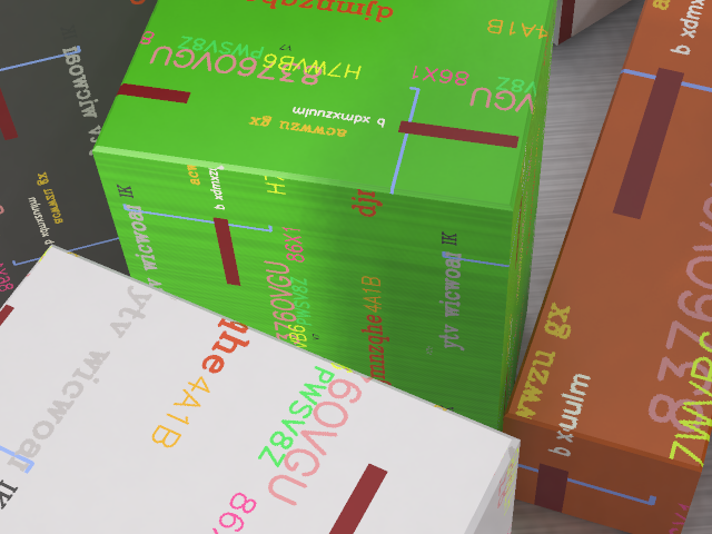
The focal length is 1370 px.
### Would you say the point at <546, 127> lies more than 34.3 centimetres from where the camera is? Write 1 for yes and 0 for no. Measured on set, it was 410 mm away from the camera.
1

